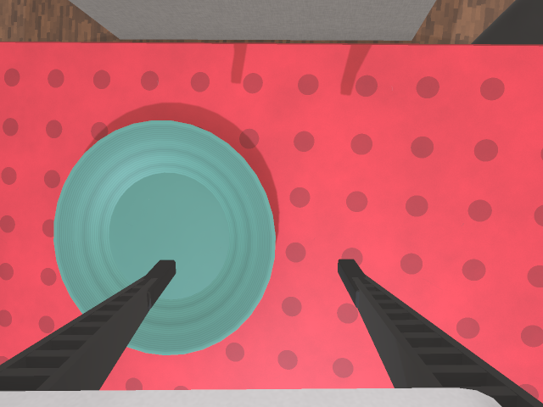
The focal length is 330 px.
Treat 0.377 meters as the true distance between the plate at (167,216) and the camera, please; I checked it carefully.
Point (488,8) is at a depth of 1.137 meters.
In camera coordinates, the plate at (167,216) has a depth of 0.377 meters.
